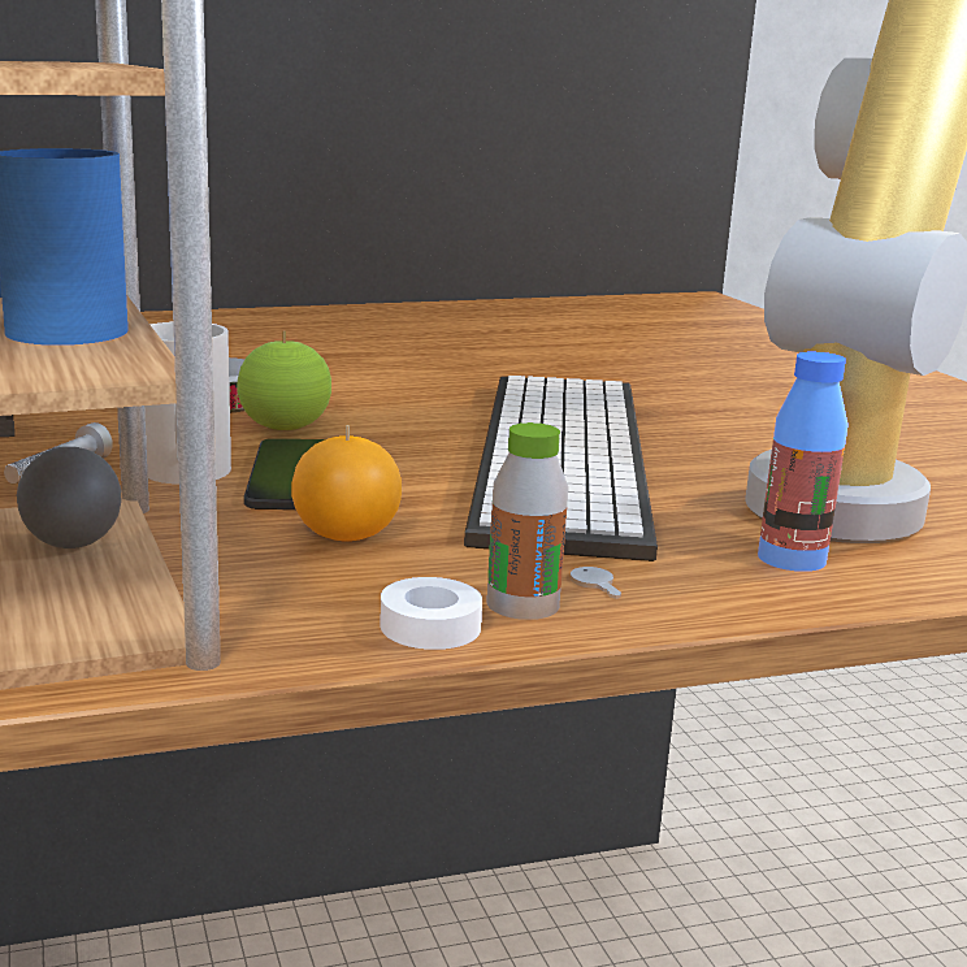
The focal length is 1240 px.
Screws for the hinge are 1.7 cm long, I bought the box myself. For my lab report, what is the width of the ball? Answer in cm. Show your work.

Depth ≈ 79.2 cm
Edges: (32, 461), (105, 533)
Size in pixels = sqrt((105 - 32)^2 + (533 - 461)^2) = 103 px
Physical size = depth * size in pixels / focal length = 79.2 * 103 / 1240 = 6.6 cm
